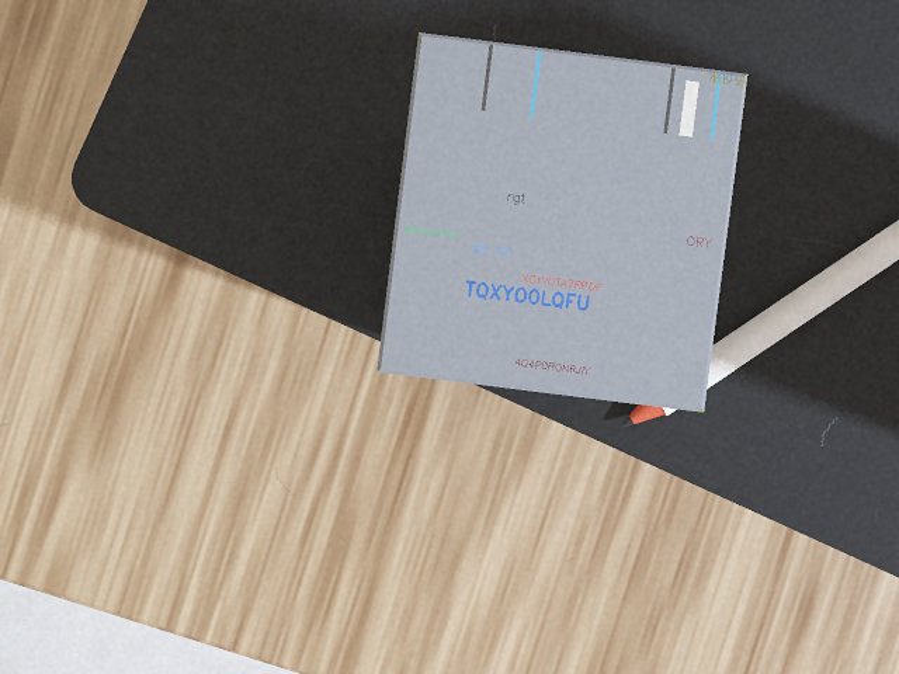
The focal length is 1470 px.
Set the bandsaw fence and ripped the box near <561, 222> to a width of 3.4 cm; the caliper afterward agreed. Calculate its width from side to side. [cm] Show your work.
Real size ≈ 3.4 cm (your figure)
So the width is 3.4 cm.
